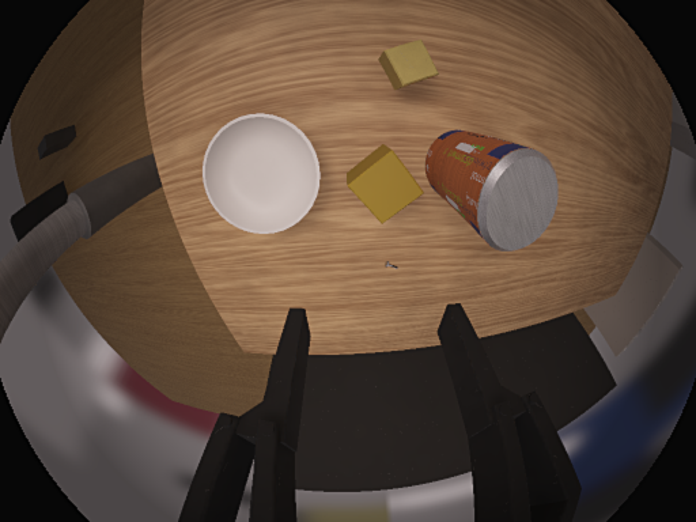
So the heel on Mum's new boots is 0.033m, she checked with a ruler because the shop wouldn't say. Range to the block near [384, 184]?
It's 0.17m away.

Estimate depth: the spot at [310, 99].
0.166m from the camera.

